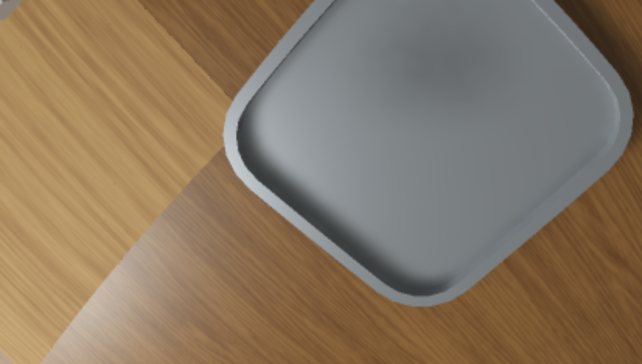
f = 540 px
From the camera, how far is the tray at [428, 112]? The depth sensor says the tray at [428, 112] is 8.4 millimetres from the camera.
Roughly 284 millimetres. The 8.4 millimetres figure must have the wrong number or unit.
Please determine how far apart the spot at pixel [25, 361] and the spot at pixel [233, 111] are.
342 millimetres or so.
